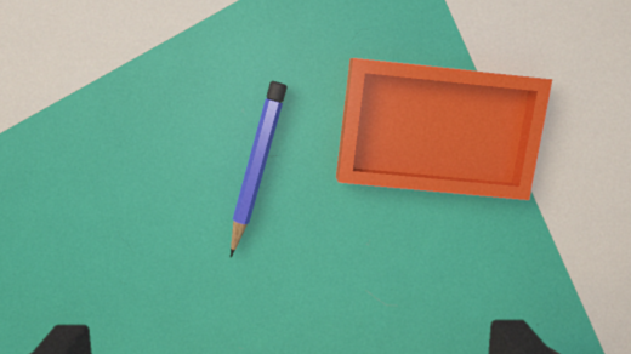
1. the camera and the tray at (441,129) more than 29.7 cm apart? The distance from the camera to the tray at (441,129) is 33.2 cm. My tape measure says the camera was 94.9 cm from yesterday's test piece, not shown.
Yes
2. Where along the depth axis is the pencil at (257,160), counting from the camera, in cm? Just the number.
32.1
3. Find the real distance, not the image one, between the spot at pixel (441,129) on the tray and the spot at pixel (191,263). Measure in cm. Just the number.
18.5
